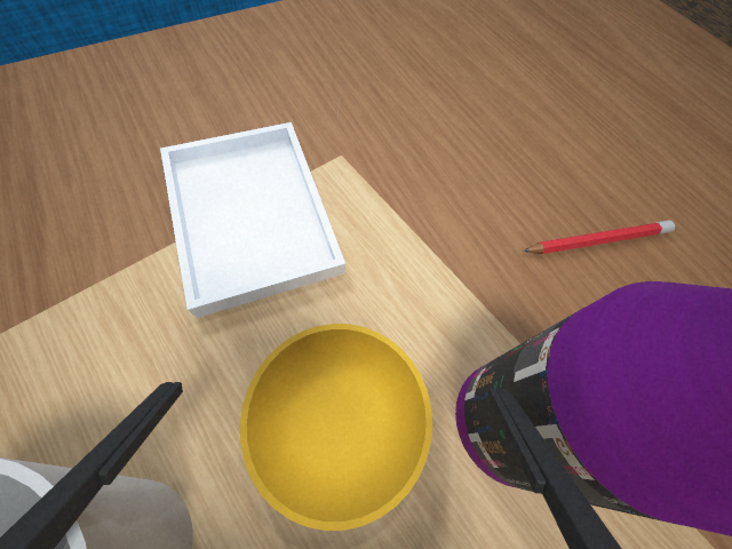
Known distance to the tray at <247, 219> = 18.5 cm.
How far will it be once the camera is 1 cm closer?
17.5 cm

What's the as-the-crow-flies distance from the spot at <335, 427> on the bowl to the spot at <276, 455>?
2.5 cm

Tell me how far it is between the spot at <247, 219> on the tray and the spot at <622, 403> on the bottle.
17 cm

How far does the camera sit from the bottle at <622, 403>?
6.6 cm

